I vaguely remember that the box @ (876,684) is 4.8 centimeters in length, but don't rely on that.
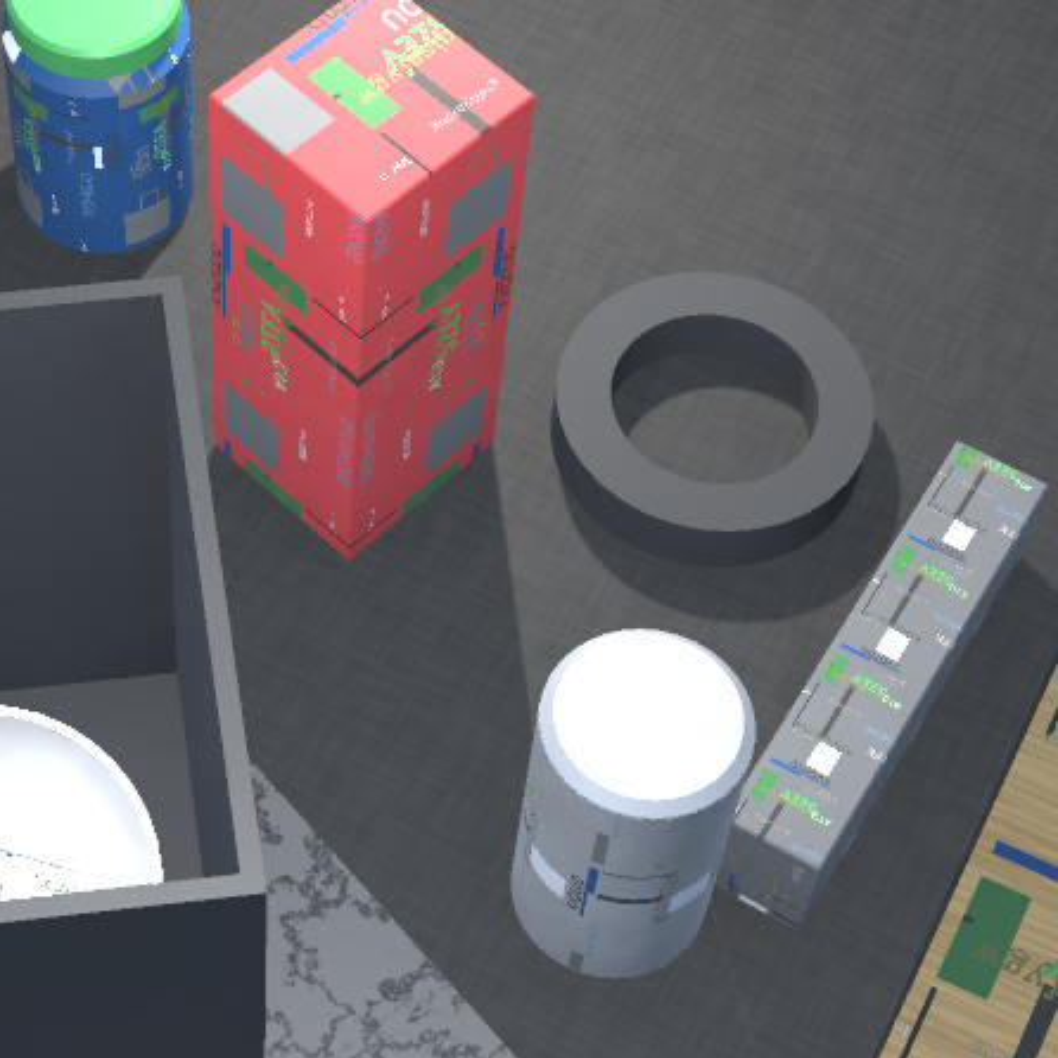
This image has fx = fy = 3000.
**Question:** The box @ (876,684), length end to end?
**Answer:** 18.3 centimeters

